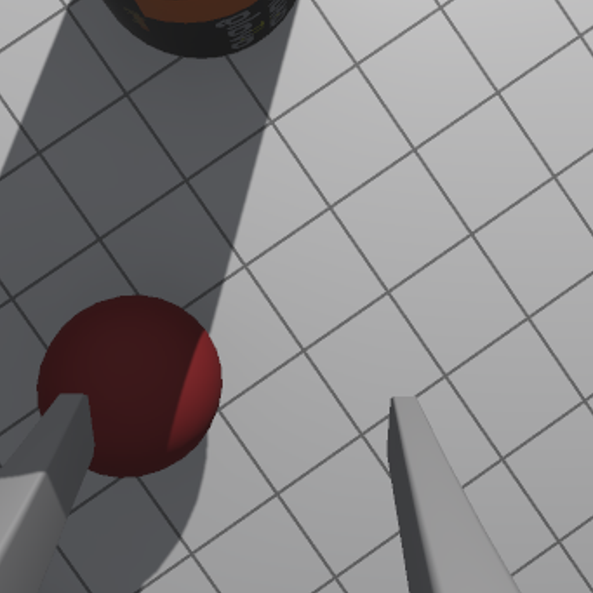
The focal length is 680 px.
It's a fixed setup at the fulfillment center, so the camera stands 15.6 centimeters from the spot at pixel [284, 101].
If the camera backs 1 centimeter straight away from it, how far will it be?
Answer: 16.6 centimeters
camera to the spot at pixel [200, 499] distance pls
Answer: 16.3 centimeters
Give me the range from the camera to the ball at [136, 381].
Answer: 12.5 centimeters
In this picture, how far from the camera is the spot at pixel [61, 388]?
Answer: 12.6 centimeters
